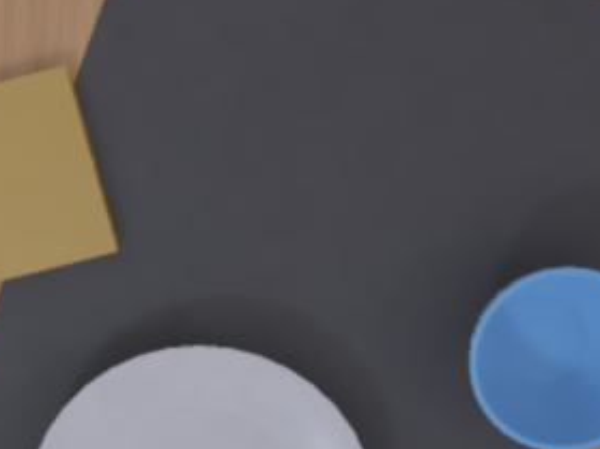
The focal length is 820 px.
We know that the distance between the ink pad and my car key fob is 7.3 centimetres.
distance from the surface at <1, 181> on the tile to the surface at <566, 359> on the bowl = 28.2 centimetres
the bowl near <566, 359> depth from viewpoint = 41.9 centimetres
